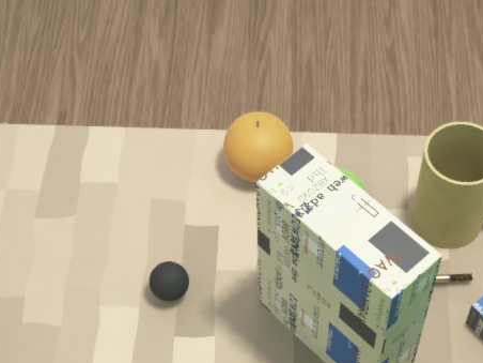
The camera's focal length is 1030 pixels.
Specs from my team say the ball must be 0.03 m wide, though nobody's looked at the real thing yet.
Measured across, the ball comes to 0.04 m.
